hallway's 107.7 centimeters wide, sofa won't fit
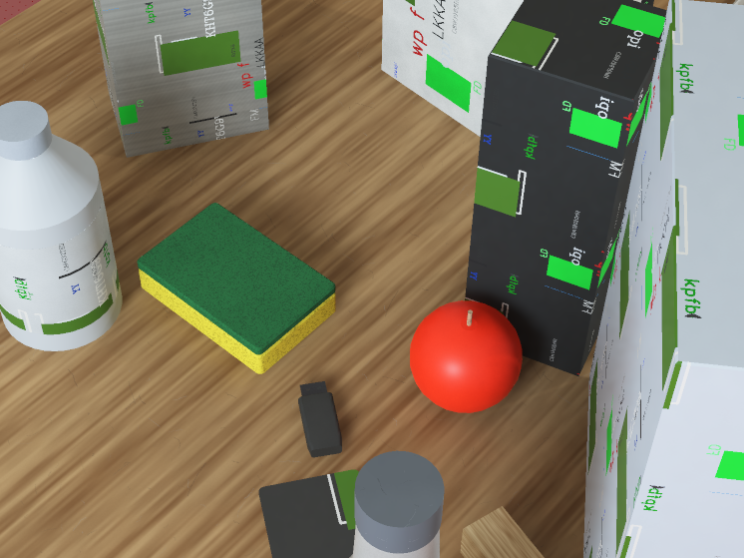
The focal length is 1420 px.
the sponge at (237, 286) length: 10.1 centimeters.
